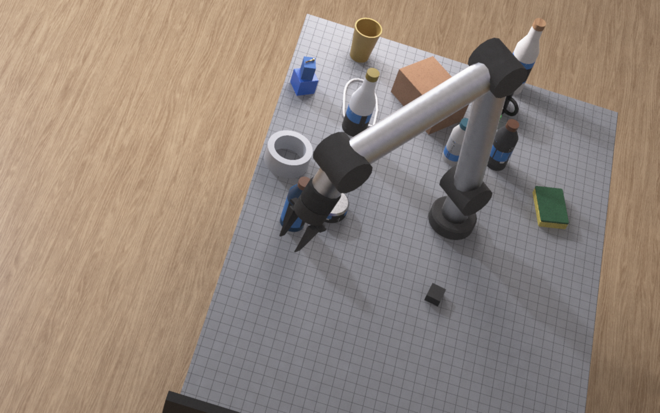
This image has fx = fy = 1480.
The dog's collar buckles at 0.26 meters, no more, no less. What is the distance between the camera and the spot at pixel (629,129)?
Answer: It's about 4.78 meters away.
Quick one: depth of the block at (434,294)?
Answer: 3.31 meters.
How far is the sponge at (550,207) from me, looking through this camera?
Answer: 3.55 meters from the camera.
